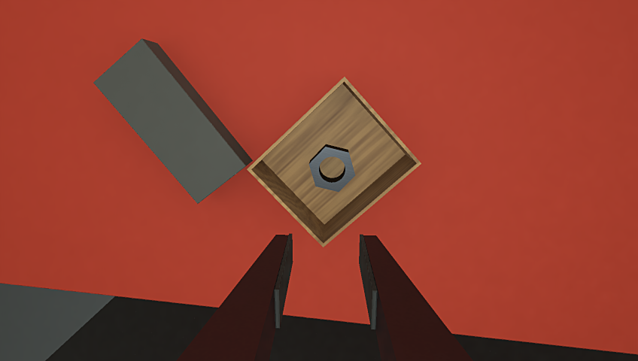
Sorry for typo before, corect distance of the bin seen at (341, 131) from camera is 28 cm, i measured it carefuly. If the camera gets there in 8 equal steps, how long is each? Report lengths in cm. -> 3.5 centimeters
